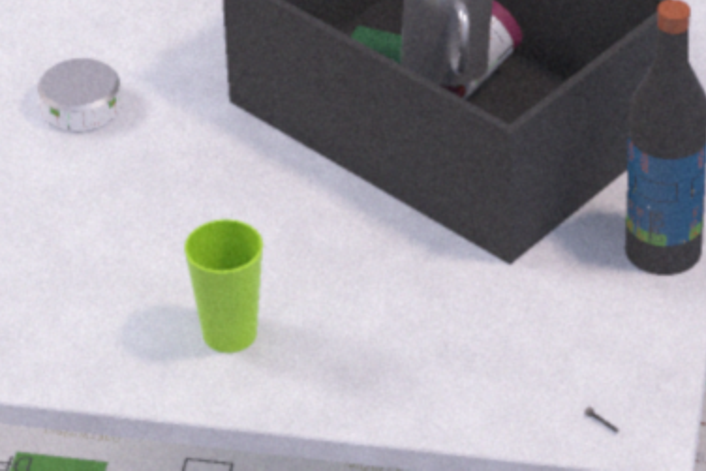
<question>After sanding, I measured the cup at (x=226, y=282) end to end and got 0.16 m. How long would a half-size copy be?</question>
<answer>0.08 m.</answer>
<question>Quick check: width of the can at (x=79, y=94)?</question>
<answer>0.11 m.</answer>
